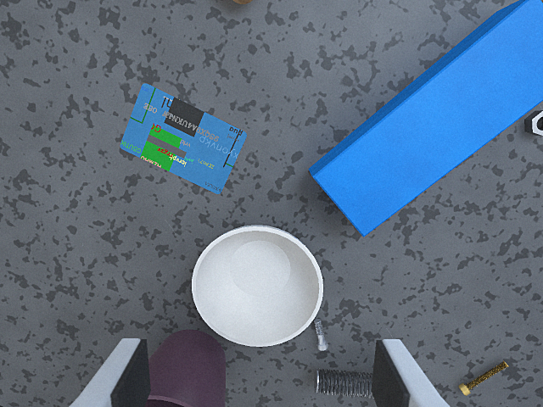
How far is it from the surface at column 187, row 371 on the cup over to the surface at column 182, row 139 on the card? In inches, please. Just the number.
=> 6.7
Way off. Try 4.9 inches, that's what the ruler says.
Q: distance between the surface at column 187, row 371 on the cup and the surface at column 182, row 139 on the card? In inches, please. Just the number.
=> 4.9
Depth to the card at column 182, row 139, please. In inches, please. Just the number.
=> 7.6
